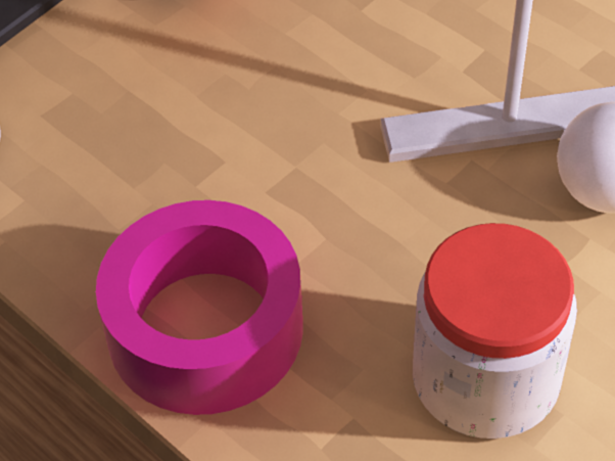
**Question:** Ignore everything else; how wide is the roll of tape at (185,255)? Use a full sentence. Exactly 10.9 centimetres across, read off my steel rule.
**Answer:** The roll of tape at (185,255) measures 10.9 centimetres across.

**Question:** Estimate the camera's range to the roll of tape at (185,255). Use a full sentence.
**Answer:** The distance from the camera to the roll of tape at (185,255) is 81.4 centimetres.

